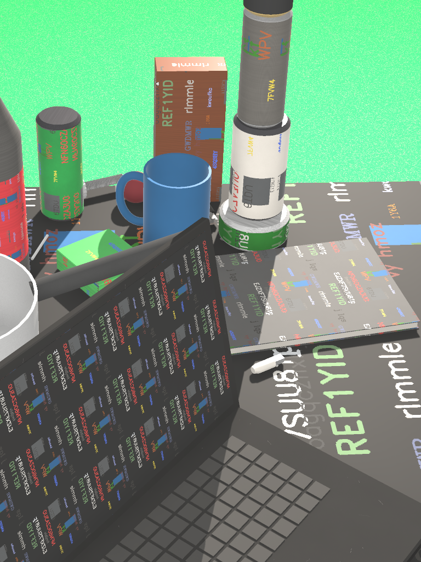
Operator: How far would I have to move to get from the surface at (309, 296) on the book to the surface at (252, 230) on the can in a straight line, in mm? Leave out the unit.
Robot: 115
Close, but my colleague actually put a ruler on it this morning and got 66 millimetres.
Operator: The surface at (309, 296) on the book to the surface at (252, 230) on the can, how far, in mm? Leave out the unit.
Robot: 66
